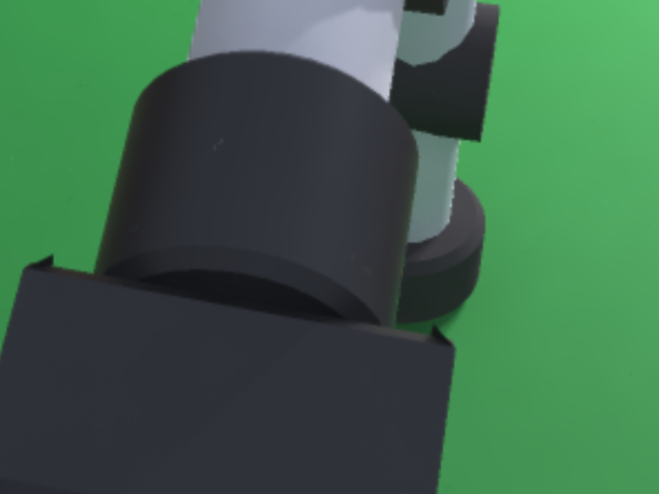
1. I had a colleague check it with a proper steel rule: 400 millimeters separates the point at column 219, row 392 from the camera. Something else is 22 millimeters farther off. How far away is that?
It works out to 422 millimeters.
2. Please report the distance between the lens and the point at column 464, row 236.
Depth: 950 millimeters.
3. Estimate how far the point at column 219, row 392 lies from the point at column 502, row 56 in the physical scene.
I get 706 millimeters.
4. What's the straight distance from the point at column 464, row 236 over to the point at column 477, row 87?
I get 89 millimeters.
